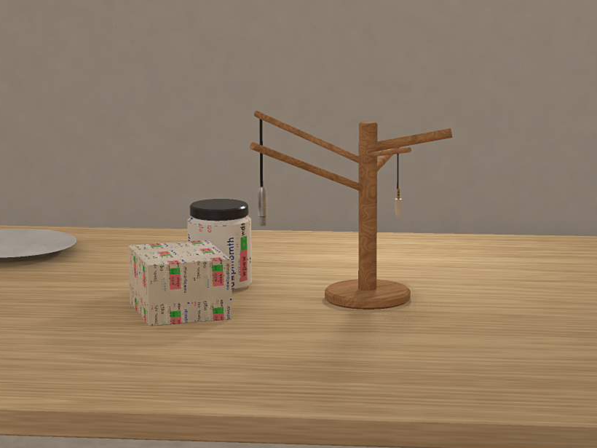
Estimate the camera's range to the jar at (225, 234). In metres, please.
2.18 m

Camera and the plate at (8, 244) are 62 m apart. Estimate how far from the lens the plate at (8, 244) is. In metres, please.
That 62 m doesn't fit this picture. I'd estimate 2.47 m.

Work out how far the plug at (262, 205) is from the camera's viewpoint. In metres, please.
2.23 m

